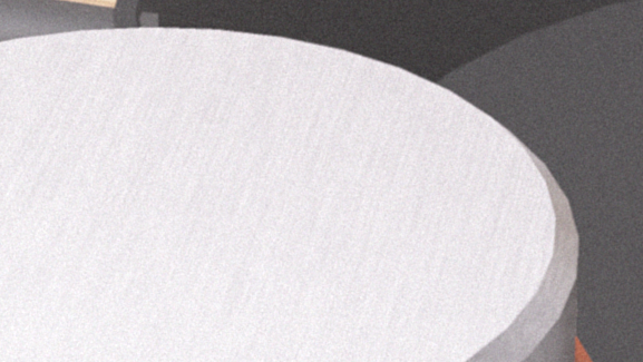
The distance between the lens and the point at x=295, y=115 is 35 cm.
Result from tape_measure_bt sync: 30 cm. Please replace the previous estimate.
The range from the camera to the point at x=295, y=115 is 30 cm.
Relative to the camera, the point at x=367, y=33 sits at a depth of 50.1 cm.
